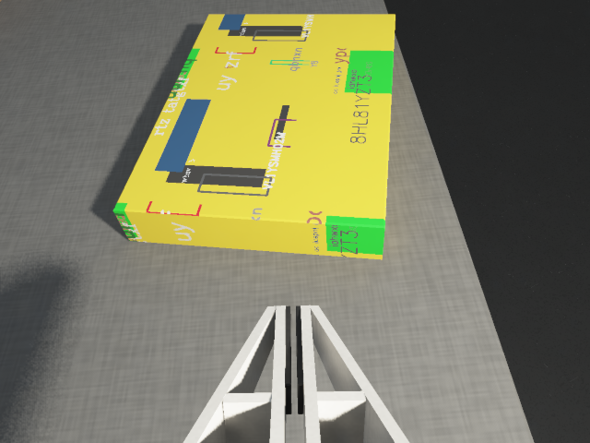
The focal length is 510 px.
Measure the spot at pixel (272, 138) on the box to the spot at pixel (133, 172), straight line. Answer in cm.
7.6 centimeters.
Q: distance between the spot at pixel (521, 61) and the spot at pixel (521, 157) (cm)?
37.1 centimeters.
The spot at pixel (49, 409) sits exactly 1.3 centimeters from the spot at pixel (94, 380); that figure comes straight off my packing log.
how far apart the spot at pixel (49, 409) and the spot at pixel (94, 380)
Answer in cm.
1.3 centimeters.
